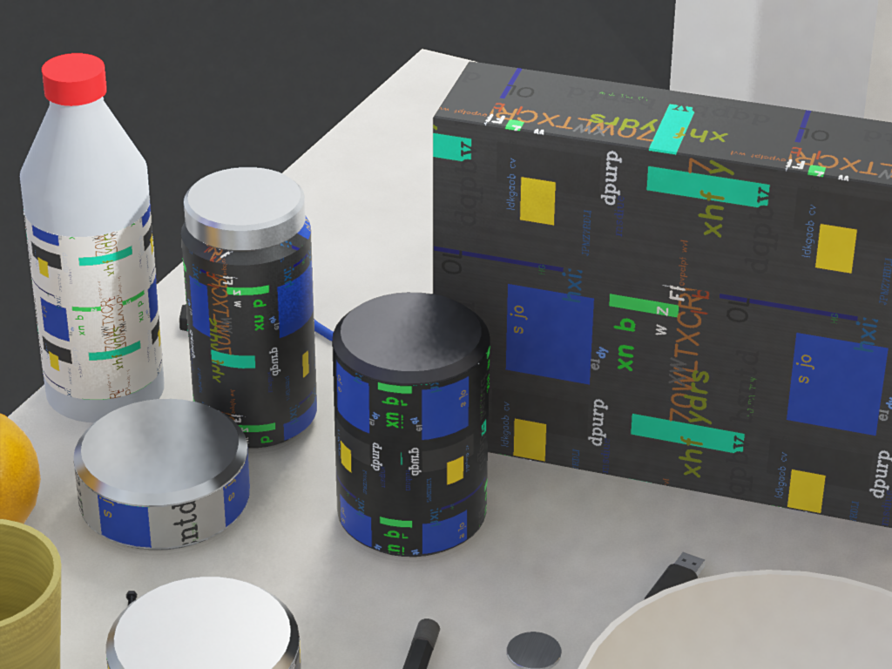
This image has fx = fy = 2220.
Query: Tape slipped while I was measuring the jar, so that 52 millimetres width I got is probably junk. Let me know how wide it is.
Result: I'd say 63 millimetres.
